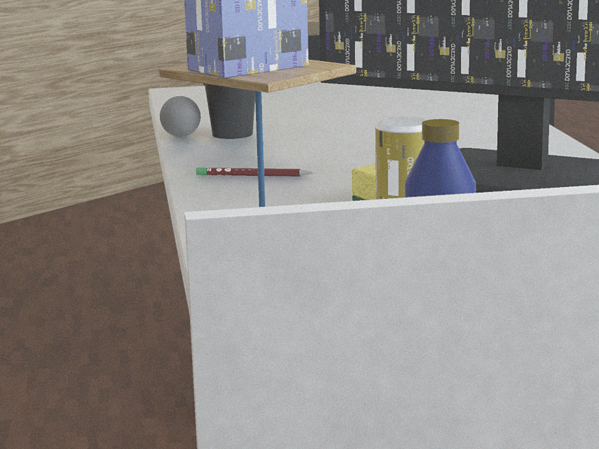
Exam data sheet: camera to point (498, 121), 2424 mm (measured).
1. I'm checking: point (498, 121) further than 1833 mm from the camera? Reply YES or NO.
YES.
